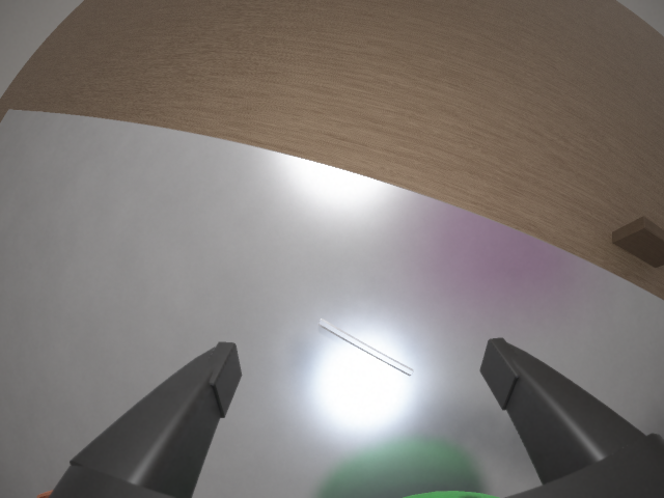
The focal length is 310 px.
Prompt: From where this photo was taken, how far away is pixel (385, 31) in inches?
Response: 49.3 inches

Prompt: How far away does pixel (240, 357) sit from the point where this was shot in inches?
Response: 8.1 inches

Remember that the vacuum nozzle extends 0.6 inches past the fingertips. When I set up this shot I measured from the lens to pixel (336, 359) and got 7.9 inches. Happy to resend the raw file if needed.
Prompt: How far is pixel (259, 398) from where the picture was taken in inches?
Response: 7.7 inches

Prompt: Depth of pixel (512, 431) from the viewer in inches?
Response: 6.9 inches

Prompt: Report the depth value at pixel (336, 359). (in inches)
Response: 7.9 inches

